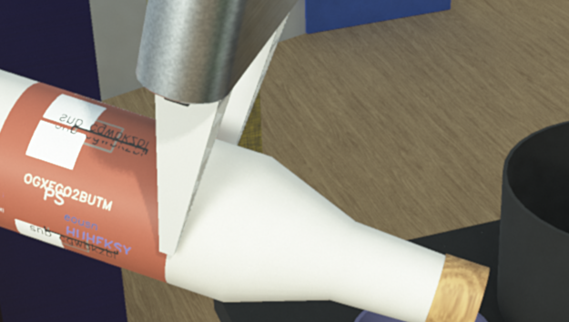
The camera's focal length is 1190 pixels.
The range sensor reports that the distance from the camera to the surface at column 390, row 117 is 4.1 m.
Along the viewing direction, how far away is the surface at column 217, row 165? 0.566 m.
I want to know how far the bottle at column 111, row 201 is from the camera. 0.561 m.
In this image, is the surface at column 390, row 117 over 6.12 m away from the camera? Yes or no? No.
